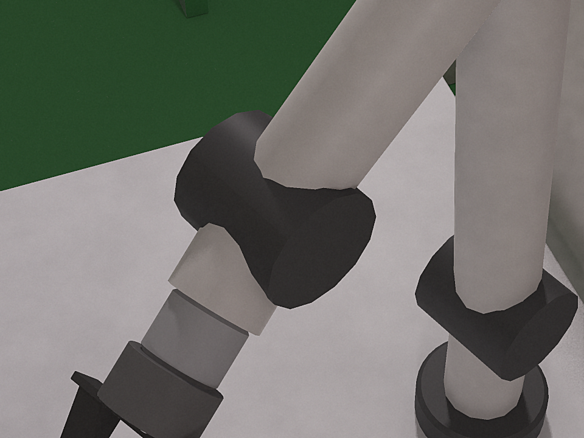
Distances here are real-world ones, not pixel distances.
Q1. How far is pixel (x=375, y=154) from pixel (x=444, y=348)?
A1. 15.9 in

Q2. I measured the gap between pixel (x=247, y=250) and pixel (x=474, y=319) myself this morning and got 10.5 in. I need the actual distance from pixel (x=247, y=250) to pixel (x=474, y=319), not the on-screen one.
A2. 10.5 in

